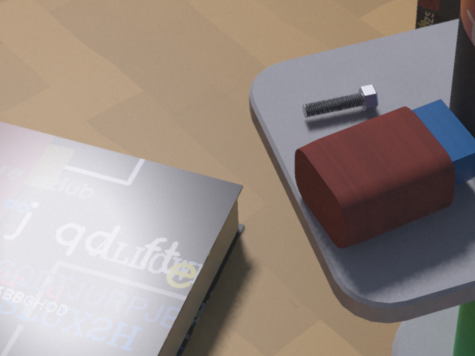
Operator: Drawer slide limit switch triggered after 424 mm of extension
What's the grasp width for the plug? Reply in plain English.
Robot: I'd put it at 28 mm.
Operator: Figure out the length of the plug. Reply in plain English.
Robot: Around 46 mm, longest side.
